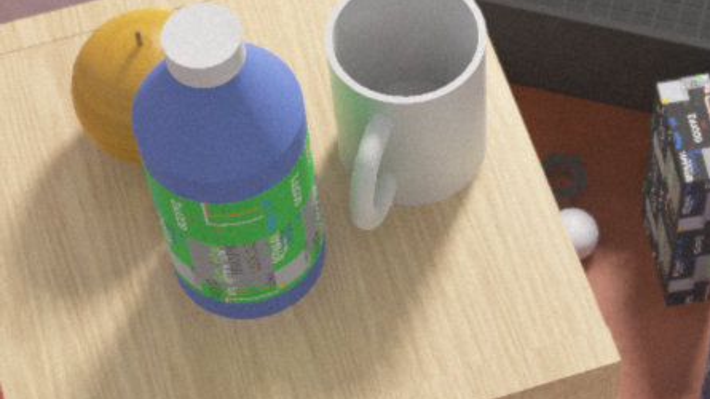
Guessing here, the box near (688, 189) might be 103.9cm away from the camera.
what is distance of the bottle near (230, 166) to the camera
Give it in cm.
75.2
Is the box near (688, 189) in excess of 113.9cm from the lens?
yes
